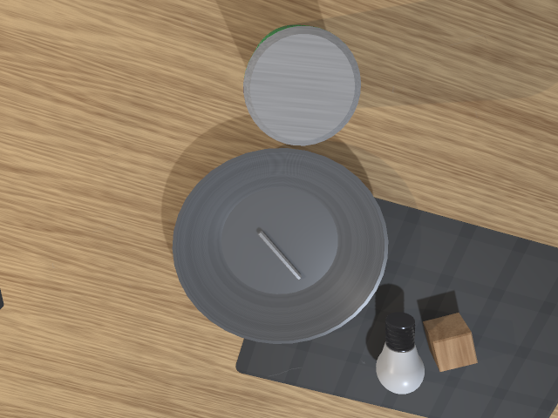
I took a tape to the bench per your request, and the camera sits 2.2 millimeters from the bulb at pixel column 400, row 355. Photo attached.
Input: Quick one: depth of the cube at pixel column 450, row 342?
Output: Close to 443 millimeters.
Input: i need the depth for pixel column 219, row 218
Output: It's roughly 428 millimeters from the lens.
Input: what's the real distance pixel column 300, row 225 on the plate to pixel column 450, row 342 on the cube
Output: Roughly 166 millimeters.
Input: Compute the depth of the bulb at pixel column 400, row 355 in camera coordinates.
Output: It looks closer to 445 millimeters, so I'd double-check that 2.2 millimeters.
